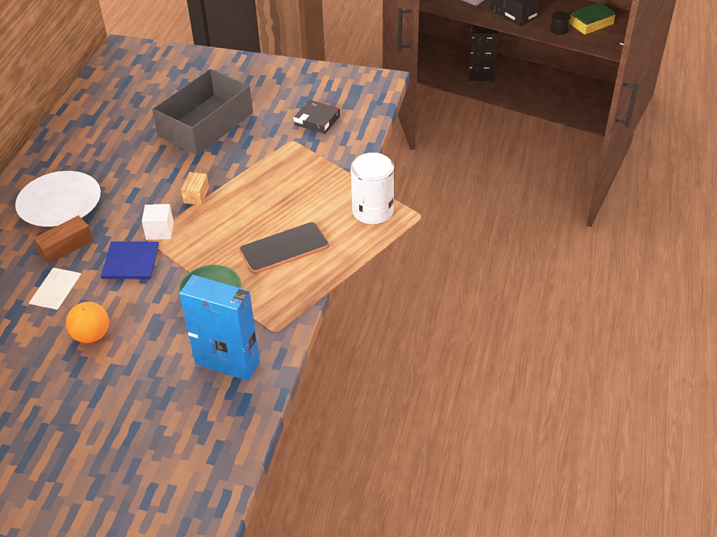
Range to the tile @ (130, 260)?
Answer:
1.66m
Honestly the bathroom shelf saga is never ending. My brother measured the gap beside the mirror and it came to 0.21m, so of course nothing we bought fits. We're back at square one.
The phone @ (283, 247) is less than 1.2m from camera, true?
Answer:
no
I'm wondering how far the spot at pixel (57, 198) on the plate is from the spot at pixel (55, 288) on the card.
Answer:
0.23m
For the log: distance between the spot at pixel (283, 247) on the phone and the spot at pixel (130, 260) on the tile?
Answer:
0.26m
